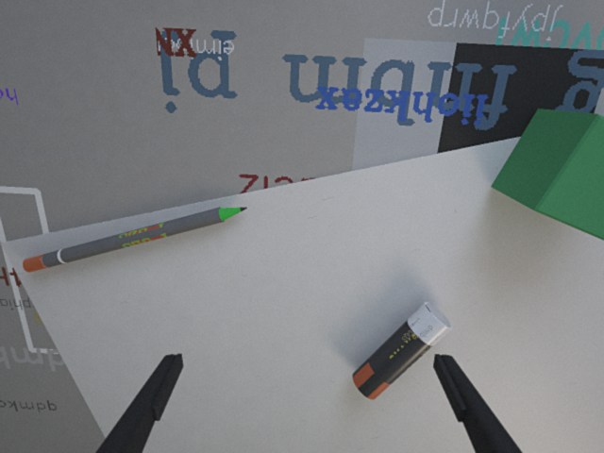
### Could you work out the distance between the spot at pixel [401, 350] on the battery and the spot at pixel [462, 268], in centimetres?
6 cm.

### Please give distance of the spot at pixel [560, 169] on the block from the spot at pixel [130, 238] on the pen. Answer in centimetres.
22 cm.

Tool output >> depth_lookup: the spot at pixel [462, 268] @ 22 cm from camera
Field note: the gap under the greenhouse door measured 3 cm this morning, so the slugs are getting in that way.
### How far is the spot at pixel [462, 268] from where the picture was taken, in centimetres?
22 cm.

